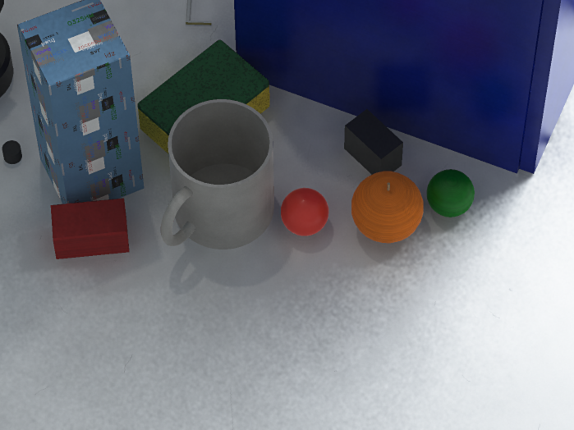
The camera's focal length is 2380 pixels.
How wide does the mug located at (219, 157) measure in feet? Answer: 0.3
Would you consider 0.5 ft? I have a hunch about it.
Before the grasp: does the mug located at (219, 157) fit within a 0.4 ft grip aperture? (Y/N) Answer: Y.
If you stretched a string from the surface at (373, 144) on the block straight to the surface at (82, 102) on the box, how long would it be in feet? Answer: 0.9
